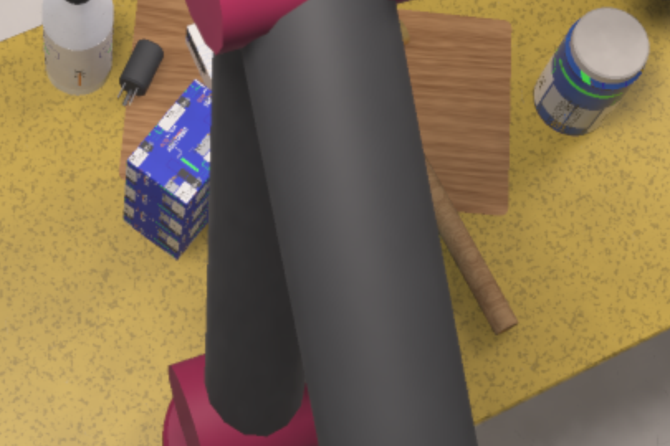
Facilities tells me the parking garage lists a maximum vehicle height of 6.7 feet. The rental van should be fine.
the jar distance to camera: 5.2 feet
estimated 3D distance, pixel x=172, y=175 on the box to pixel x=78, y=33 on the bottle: 0.6 feet
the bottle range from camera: 5.1 feet
